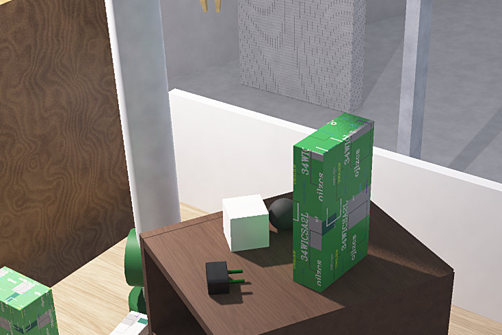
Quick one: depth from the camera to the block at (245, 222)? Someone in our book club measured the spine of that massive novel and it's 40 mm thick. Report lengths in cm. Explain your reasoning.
Physical size ≈ 5.3 cm
Edge pixels: (223, 225), (268, 219)
Size in pixels = √((268 - 223)² + (225 - 219)²) = 45 px
Focal length ≈ 970 px
Distance = focal length · physical size / size in pixels = 970 · 5.3 / 45 = 114.2 cm
